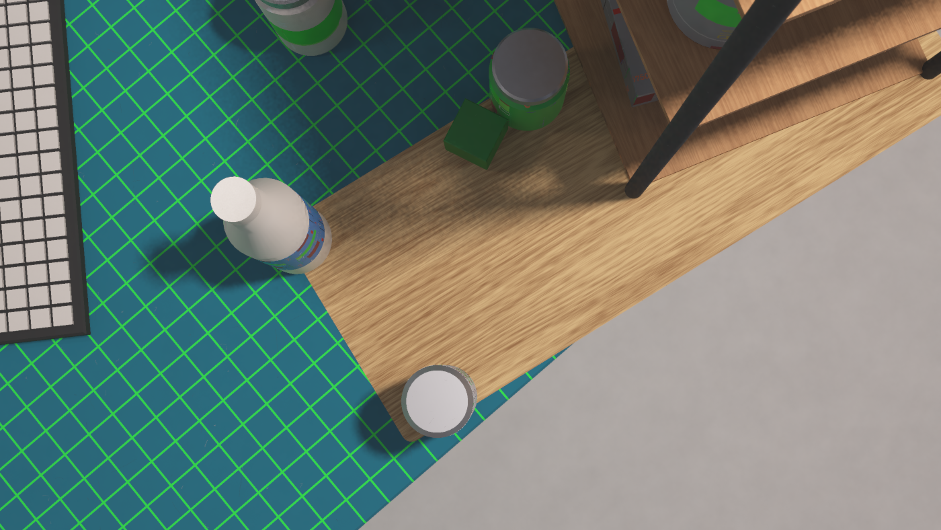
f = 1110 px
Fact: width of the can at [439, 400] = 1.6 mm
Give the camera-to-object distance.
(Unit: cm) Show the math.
1.6 mm can't be right, so I'll go by the picture.
Actual size ~ 5.4 cm
Opposite edges: (401, 401), (476, 401)
Apparent size = 476 - 401 = 75 px
Distance from the camera = focal length * actual size / apparent size = 1110 * 5.4 / 75 = 79.9 cm
